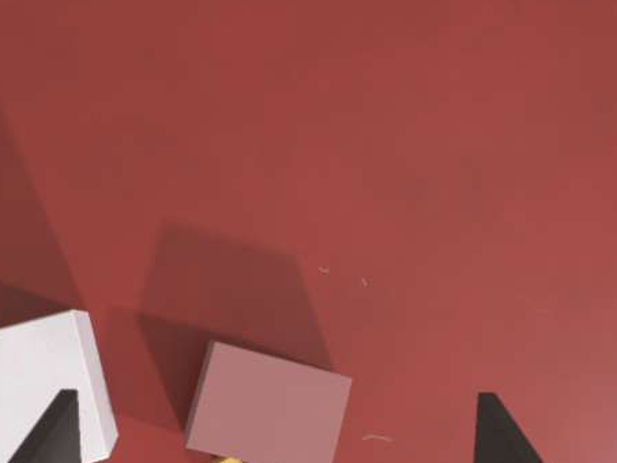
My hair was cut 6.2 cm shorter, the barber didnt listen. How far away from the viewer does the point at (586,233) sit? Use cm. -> 31.6
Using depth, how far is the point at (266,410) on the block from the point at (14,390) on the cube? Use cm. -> 8.4
